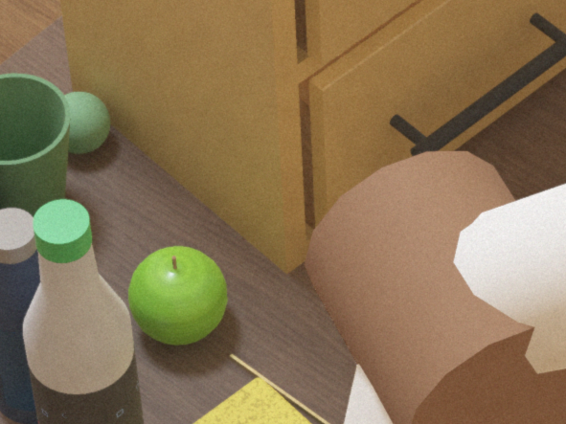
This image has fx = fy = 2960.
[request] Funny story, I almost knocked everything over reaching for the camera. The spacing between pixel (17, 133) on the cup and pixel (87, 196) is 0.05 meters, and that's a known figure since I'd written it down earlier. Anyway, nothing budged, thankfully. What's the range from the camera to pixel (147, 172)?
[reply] 1.57 meters.
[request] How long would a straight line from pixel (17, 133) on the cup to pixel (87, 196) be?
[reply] It comes to 0.05 meters.
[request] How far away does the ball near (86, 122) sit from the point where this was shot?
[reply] That's 1.56 meters.
